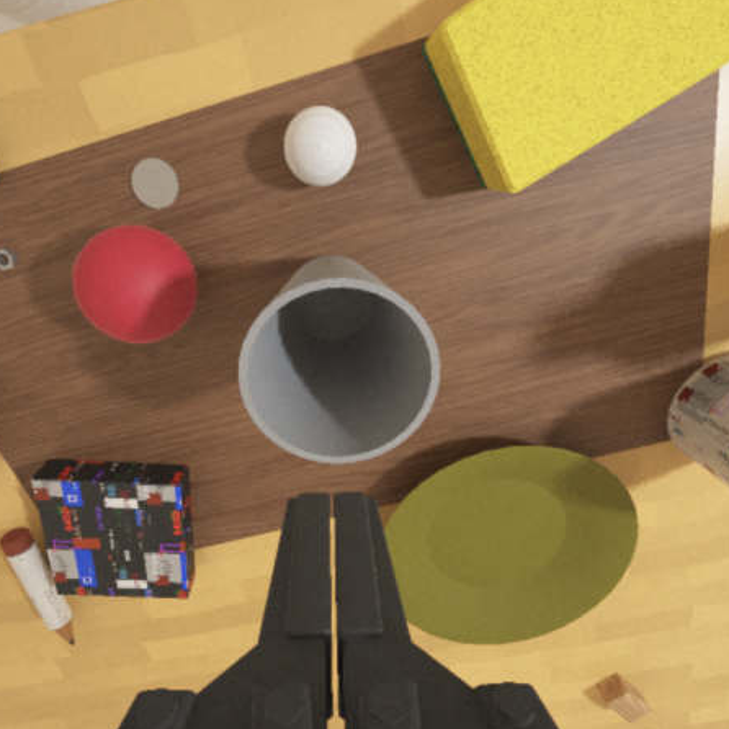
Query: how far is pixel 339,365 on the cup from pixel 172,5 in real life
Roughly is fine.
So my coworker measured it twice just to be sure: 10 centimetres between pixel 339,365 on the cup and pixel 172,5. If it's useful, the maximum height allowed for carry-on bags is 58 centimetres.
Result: No need to estimate: it's 10 centimetres.
